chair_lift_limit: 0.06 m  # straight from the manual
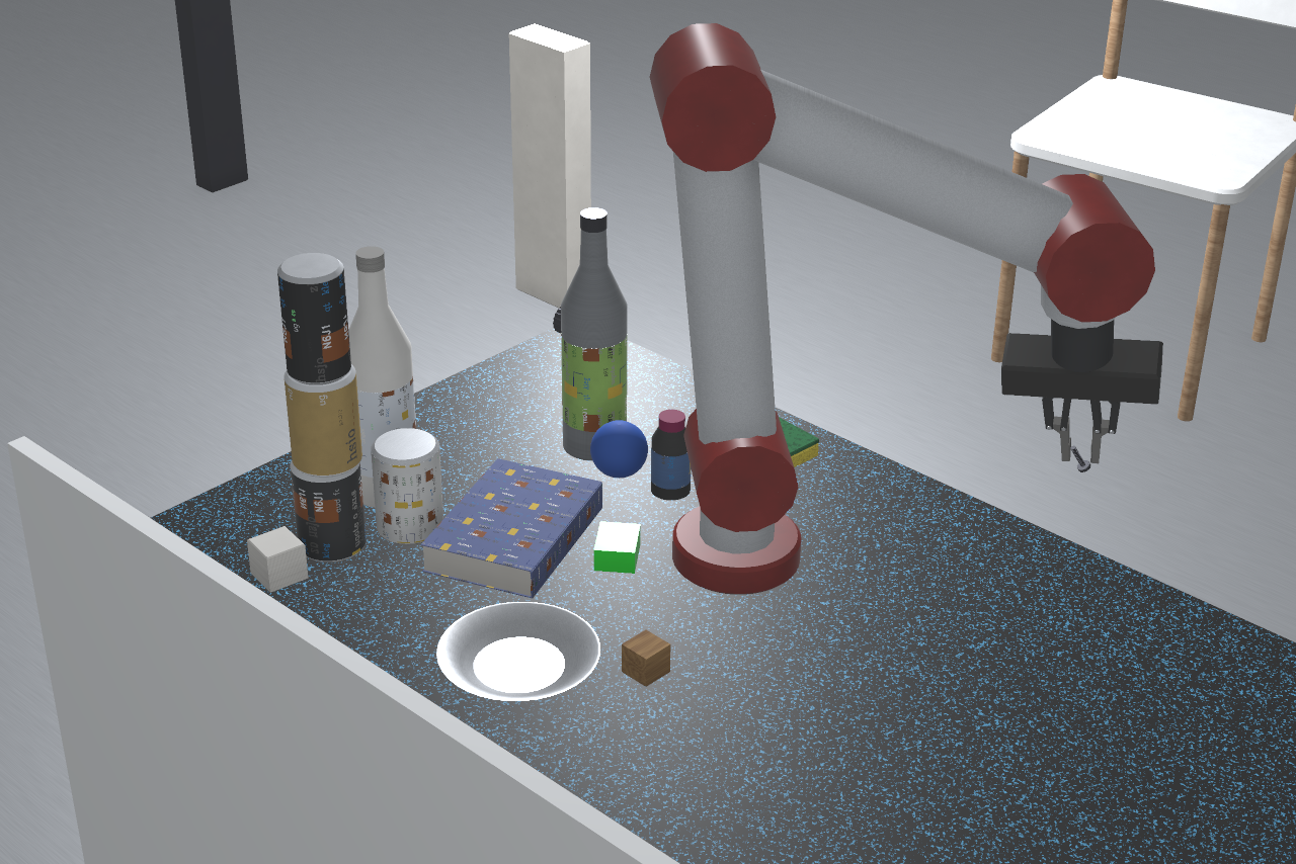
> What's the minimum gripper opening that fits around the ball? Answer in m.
Roughly 0.06 m
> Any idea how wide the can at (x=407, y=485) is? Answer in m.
Roughly 0.07 m
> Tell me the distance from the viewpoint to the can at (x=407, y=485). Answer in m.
Roughly 2.11 m
